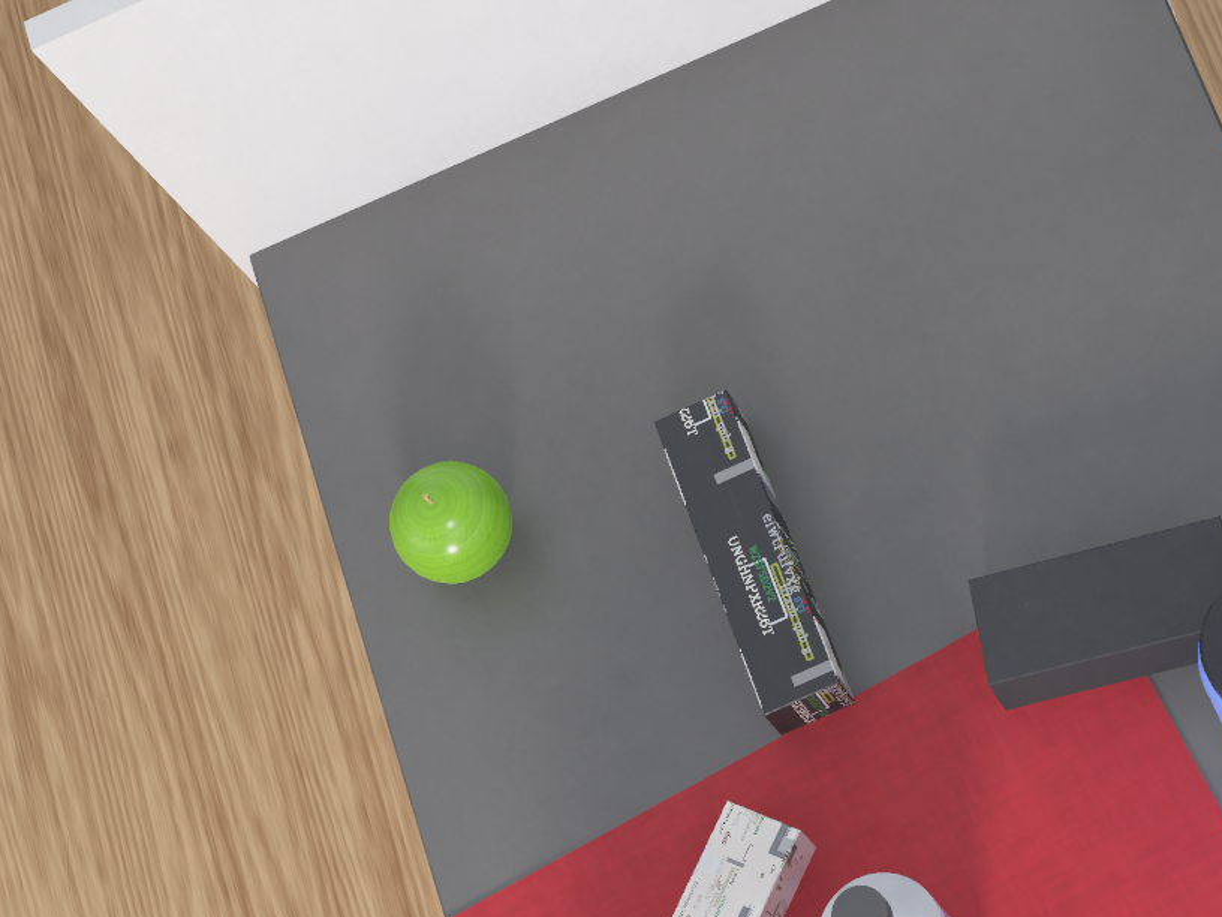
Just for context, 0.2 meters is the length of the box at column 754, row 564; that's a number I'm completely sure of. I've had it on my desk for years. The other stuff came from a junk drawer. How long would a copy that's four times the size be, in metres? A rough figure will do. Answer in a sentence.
Going by the figure you gave, it's 0.8 meters.
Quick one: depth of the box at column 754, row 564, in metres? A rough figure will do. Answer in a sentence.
The z-distance from the camera to the box at column 754, row 564 is 1.9 meters.
